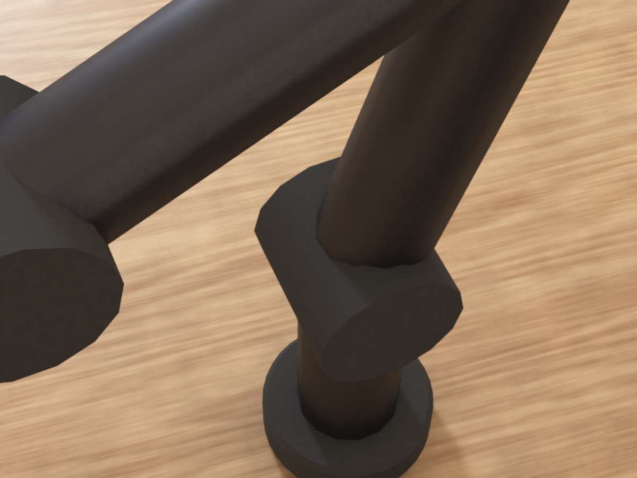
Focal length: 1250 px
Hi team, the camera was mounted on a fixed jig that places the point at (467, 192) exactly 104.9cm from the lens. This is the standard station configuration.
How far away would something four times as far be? 419.6cm
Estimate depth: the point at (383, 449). 87.4cm
